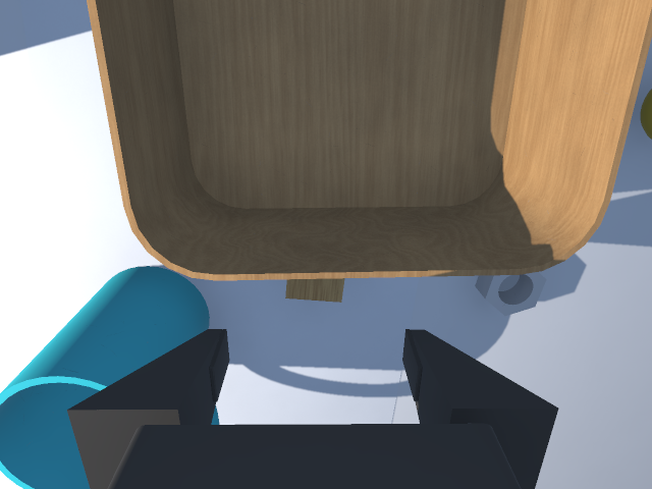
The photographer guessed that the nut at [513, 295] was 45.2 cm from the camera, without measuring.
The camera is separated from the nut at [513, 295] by 26.4 cm.
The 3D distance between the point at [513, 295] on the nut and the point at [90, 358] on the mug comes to 23 cm.
